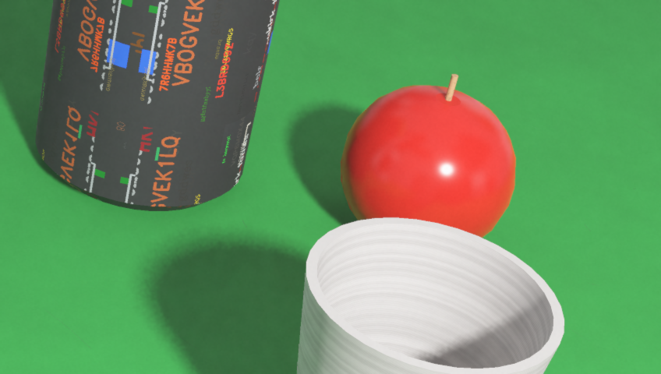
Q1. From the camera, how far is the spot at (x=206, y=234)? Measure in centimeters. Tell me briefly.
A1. Roughly 55.2 cm from the viewpoint.

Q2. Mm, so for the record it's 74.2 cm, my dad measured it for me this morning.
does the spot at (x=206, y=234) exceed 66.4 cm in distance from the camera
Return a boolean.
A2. true

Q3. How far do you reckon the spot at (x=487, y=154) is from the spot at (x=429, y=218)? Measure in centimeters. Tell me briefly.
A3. 4.3 cm

